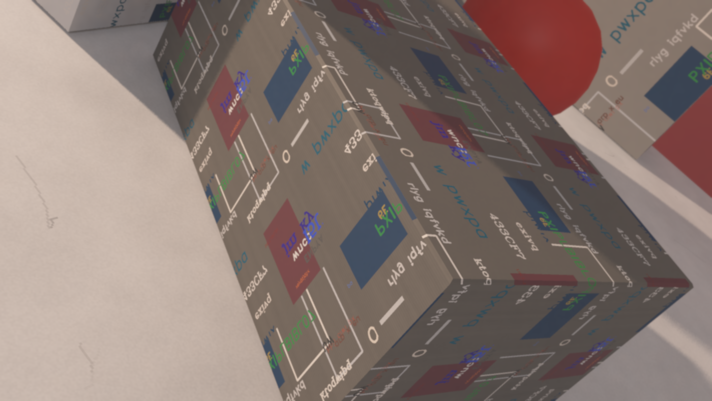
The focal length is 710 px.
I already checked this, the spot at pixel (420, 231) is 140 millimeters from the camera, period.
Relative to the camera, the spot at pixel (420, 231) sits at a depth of 140 millimeters.
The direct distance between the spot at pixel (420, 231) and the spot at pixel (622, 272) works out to 65 millimeters.
